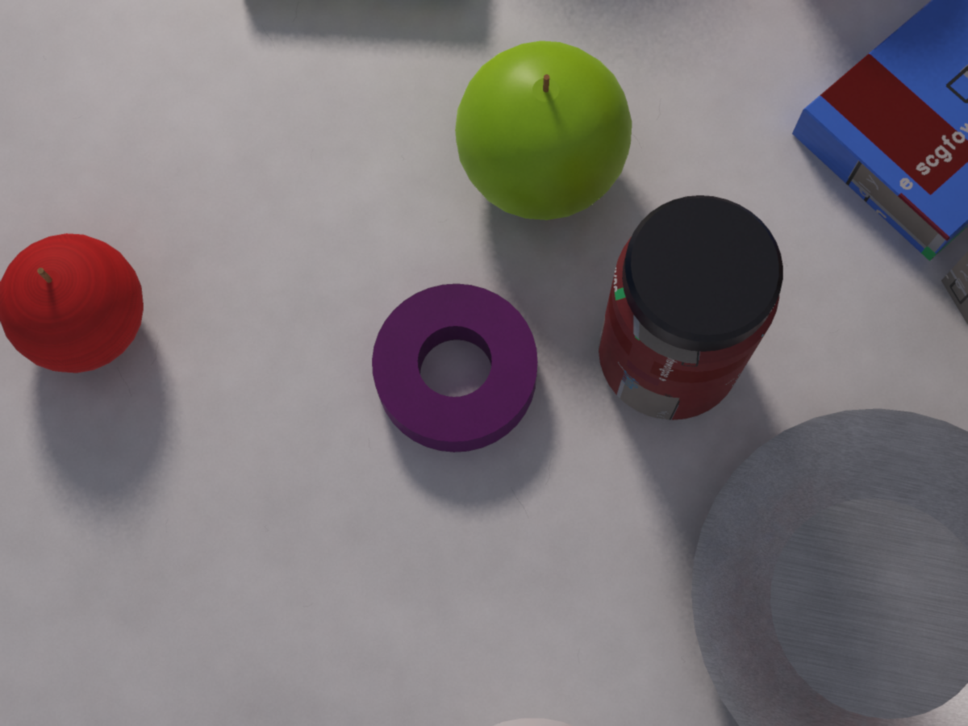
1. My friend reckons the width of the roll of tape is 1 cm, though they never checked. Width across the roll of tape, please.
7.1 cm
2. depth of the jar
44.8 cm
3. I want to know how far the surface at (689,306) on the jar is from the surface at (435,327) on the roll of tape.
13.2 cm
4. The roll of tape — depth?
53.9 cm
